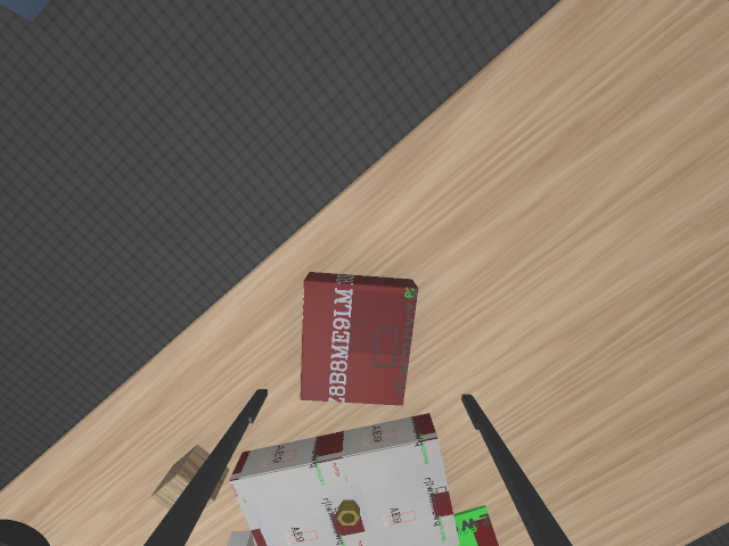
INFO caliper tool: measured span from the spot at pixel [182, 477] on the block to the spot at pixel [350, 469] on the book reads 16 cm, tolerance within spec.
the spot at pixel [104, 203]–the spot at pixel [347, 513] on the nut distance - 119 cm
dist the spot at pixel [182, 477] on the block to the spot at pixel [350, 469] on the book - 16 cm
